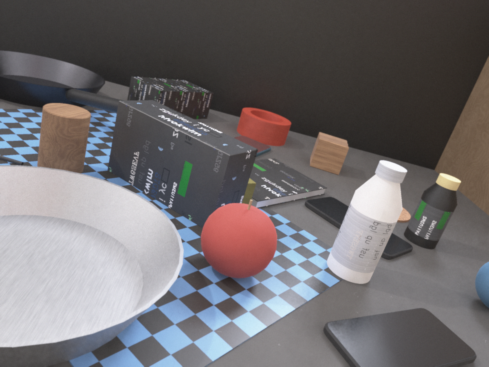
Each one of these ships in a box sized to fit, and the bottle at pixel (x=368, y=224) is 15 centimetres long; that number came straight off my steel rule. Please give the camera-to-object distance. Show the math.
True span ~ 15.0 cm (as stated)
Opposite edges: (343, 278), (395, 164)
Span in the image = sqrt((395 - 343)**2 + (278 - 164)**2) = 125 px
Focal length ~ 420 px
Depth = focal length * true span / span in the image = 420 * 15.0 / 125 = 50.4 cm
